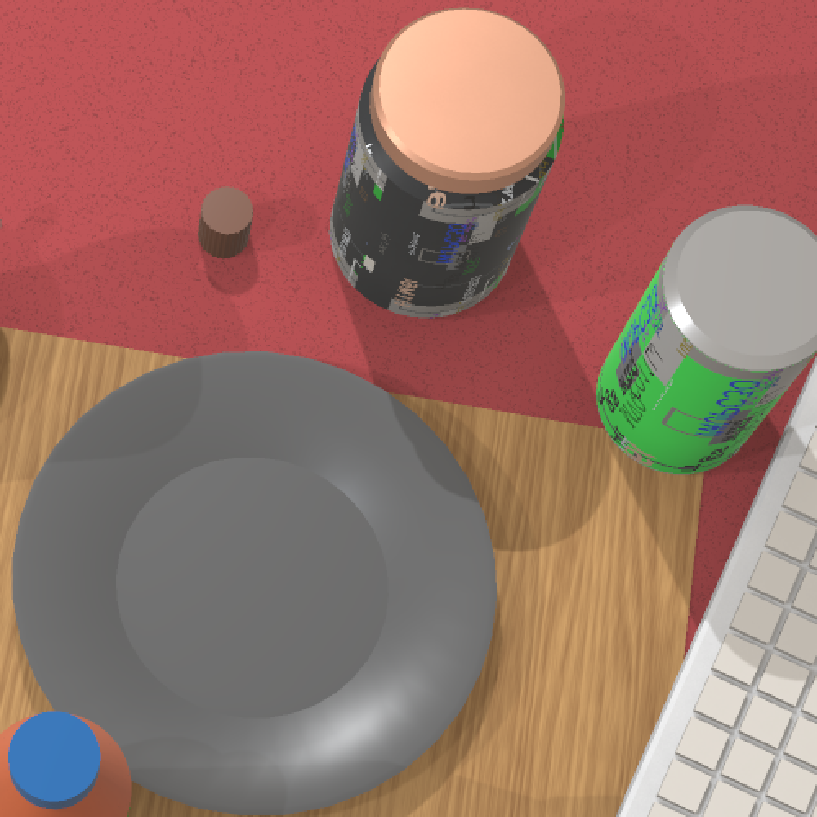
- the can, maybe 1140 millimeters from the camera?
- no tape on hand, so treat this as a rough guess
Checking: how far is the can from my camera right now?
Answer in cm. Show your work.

True span ≈ 6.5 cm
Edge pixels: (648, 286), (782, 393)
Span in the image = sqrt((782 - 648)^2 + (393 - 286)^2) = 171 px
Focal length ≈ 2390 px
Depth = focal length * true span / span in the image = 2390 * 6.5 / 171 = 90.8 cm
